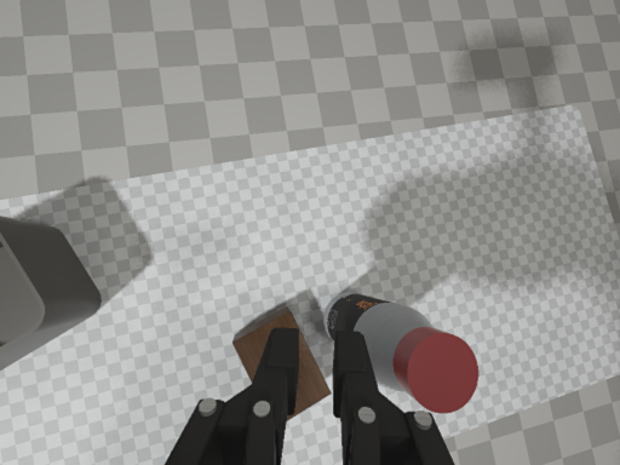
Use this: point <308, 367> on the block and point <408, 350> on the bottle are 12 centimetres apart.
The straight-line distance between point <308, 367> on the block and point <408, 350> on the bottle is 12 centimetres.
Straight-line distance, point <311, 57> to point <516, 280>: 29 centimetres.
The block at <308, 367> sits 24 centimetres from the camera.
